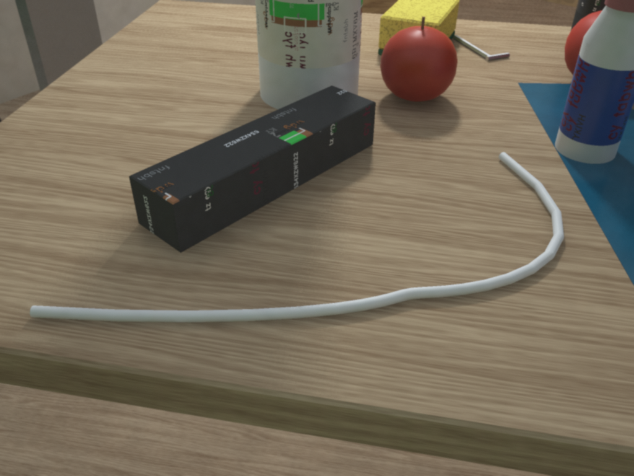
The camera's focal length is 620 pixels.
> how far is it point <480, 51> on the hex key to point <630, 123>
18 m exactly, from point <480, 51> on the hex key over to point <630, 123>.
18 m can't be right. It looks like about 17.6 centimeters.
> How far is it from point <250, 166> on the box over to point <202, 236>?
5.3 centimeters.
